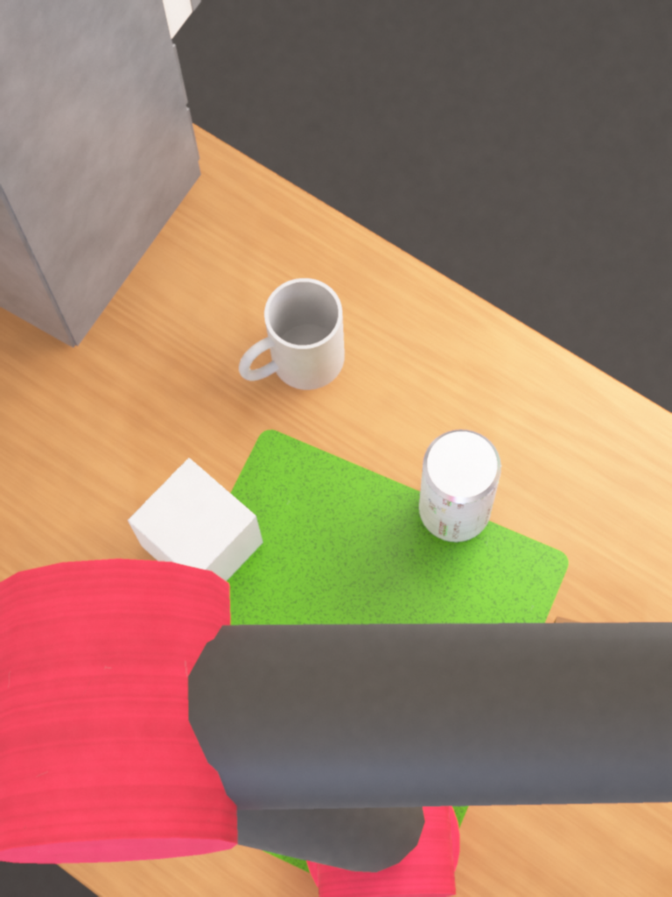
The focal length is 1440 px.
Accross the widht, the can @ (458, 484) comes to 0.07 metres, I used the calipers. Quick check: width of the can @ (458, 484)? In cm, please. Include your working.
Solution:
True size = 7.0 cm, as given
There's nothing to calculate: the width is 7.0 cm.
